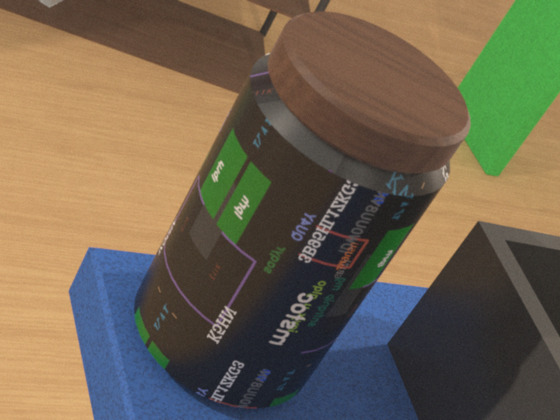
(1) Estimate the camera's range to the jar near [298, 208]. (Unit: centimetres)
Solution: 33.1
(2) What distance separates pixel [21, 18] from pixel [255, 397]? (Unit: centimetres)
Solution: 195.9
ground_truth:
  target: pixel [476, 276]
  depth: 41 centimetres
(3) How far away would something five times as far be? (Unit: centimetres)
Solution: 205
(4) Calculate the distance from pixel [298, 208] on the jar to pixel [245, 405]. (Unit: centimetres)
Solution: 9
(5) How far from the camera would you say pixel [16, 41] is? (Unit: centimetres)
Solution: 212
